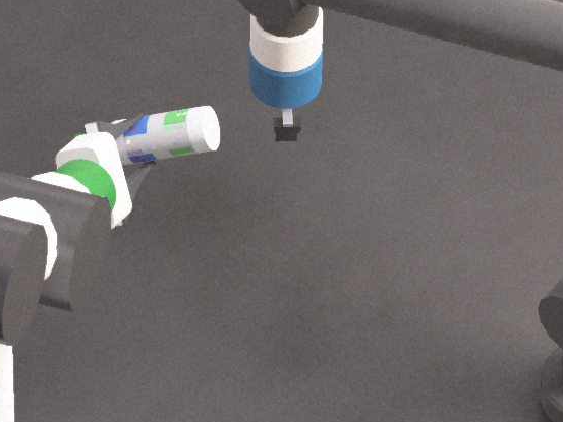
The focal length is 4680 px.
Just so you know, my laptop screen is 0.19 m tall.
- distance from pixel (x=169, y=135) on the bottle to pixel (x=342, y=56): 0.54 m.
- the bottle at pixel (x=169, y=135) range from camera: 4.45 m.
